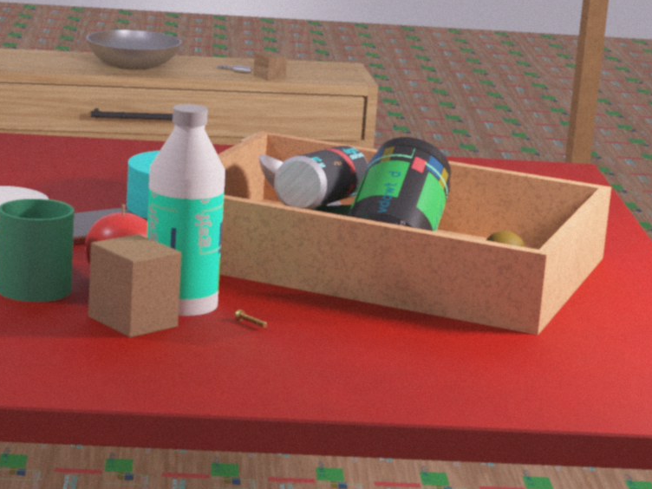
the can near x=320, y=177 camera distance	177 cm
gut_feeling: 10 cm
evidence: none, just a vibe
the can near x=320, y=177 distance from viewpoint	177 cm
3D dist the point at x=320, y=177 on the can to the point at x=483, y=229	24 cm
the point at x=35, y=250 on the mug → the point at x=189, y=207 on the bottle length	14 cm
